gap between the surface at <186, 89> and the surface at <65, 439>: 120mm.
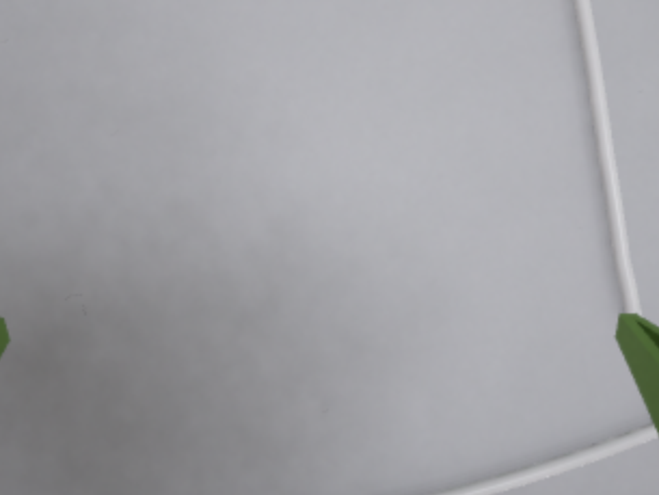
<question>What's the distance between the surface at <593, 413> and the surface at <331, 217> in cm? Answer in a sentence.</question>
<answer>Going straight from the surface at <593, 413> to the surface at <331, 217> covers 11.7 centimeters.</answer>
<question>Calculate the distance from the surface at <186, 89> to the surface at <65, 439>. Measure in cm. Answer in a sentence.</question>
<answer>The vector from the surface at <186, 89> to the surface at <65, 439> has a length of 12 centimeters.</answer>
